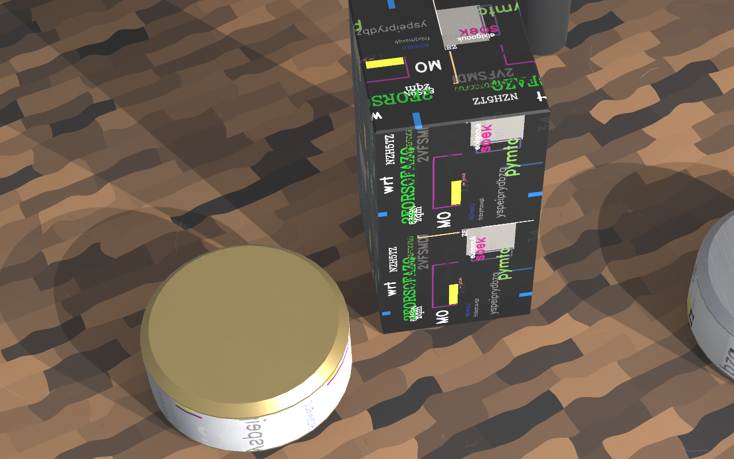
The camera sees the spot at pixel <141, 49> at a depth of 723 mm.
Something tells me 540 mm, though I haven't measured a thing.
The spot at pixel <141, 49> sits 723 mm from the camera.
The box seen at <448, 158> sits 526 mm from the camera.
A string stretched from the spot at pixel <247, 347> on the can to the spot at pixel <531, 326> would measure 126 mm.
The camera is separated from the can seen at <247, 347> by 568 mm.
